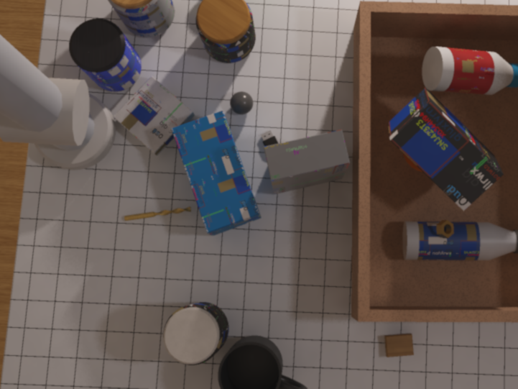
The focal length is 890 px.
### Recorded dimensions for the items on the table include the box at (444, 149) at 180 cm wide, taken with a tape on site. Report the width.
About 7.1 cm, going by the photo. Is 180 cm a typo?

